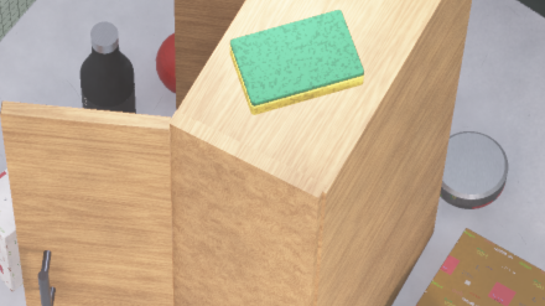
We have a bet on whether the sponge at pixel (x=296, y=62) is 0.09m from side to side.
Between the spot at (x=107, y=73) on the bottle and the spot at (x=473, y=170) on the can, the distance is 0.43m.
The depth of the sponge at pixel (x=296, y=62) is 2.69m.
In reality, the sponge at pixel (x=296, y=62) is 0.07m wide.
